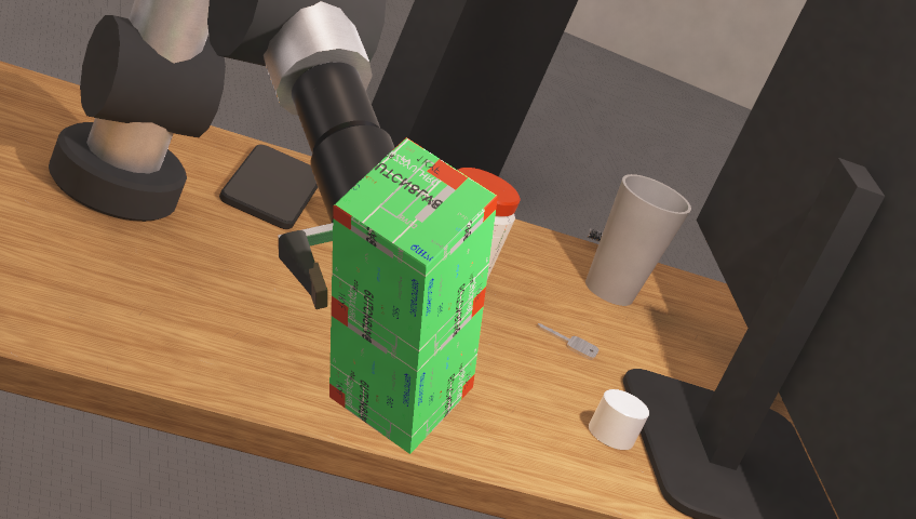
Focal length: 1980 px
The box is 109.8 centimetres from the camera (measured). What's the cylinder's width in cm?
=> 3.9
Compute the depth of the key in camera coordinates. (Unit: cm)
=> 171.7
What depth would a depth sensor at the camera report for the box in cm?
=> 109.8
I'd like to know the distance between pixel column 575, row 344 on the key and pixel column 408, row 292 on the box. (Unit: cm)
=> 63.4
